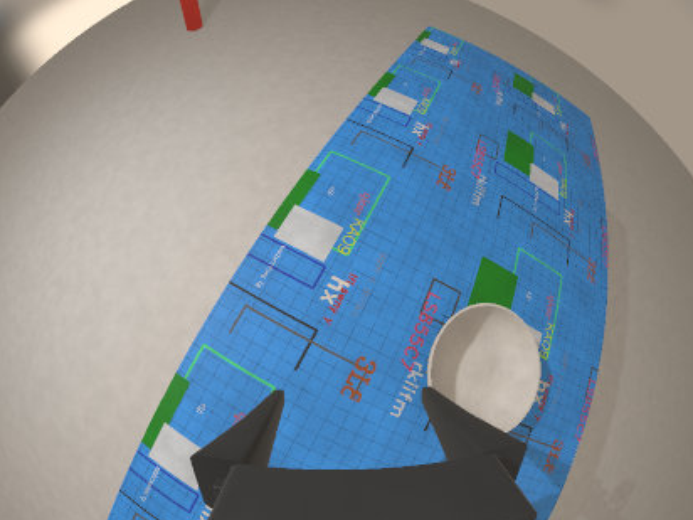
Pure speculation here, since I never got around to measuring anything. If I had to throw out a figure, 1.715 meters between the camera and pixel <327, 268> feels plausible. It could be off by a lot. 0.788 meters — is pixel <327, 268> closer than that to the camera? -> yes
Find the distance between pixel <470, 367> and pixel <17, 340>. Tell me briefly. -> They're about 1.799 meters apart.
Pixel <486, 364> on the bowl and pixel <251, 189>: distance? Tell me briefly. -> About 1.115 meters.
